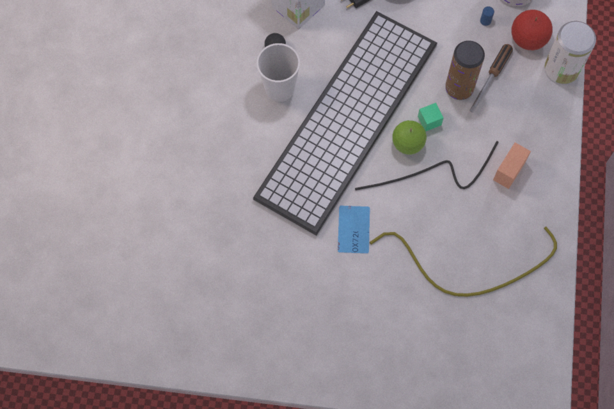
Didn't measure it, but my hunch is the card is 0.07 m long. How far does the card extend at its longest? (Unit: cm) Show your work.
Distance from the camera ≈ 186.4 cm
Edges: (353, 253), (354, 206)
Span in the image = √((354 - 353)² + (253 - 206)²) = 47 px
Focal length ≈ 1070 px
Real span = distance from the camera × span in the image / focal length = 186.4 × 47 / 1070 = 8.2 cm
